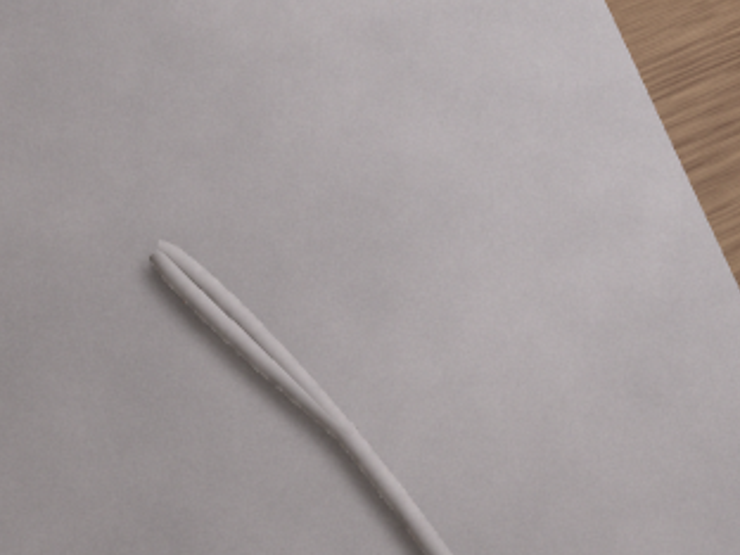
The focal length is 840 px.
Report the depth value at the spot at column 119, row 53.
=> 26.1 cm
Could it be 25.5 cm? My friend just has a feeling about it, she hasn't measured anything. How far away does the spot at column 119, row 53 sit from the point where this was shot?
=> 26.1 cm
